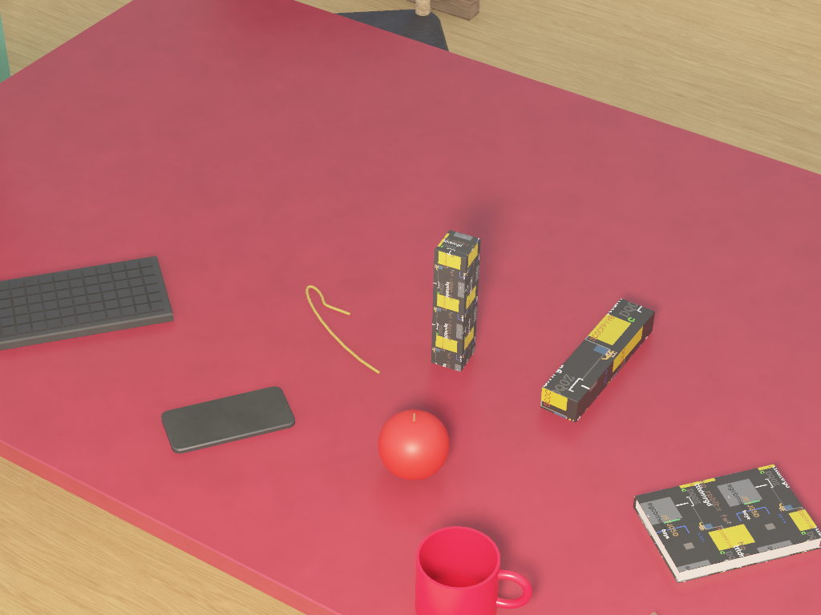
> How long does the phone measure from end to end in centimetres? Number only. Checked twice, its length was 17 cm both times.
17
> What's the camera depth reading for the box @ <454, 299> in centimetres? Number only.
224
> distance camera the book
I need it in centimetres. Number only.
207
